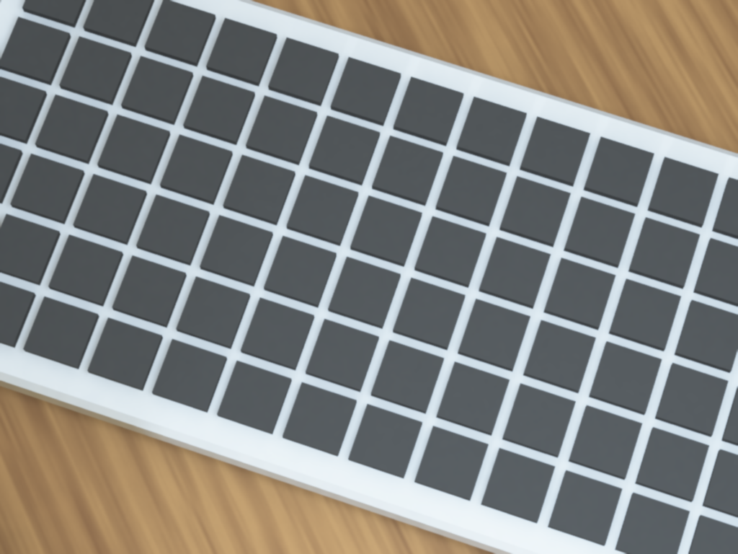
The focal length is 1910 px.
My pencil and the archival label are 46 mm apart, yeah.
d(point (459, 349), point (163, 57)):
122 mm
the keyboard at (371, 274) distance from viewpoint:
534 mm
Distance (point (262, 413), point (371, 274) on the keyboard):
50 mm
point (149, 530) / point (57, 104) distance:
124 mm
